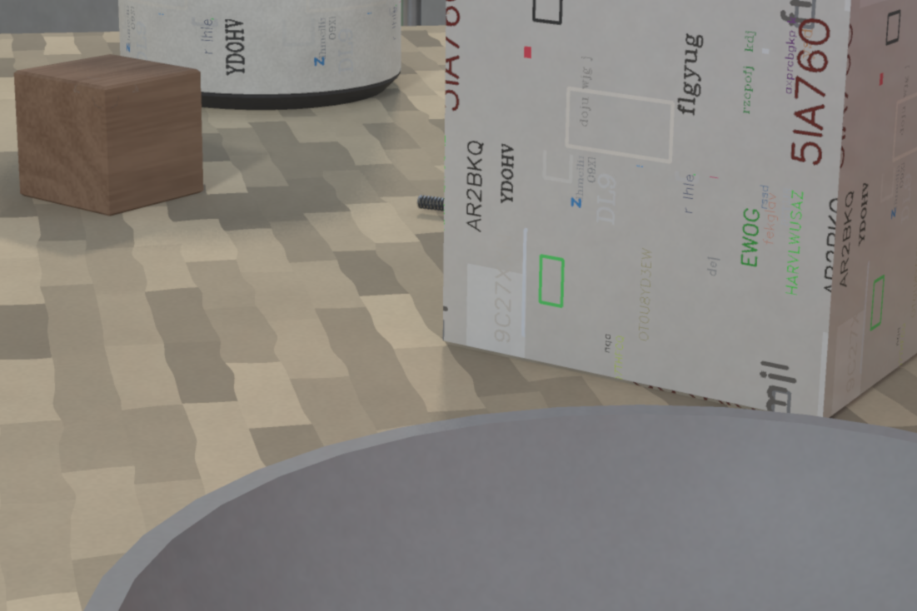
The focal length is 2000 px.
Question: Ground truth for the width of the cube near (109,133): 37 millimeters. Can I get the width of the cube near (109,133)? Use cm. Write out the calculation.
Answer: Actual size = 3.7 cm, as given
No estimate is needed, so the answer is 3.7 cm.
